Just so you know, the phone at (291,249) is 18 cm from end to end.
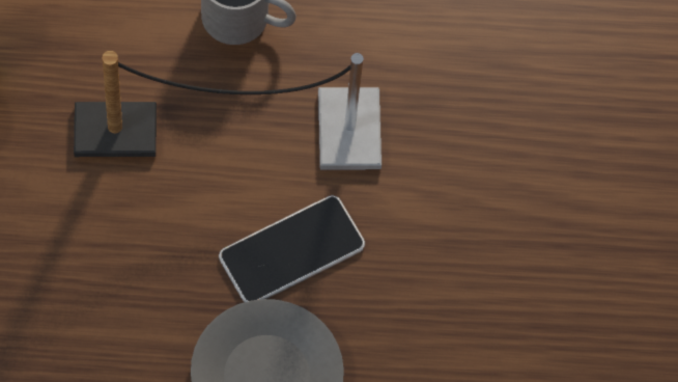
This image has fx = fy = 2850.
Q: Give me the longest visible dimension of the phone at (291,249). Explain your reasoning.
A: Actual span = 18.0 cm (from the question)
So the length is 18.0 cm.
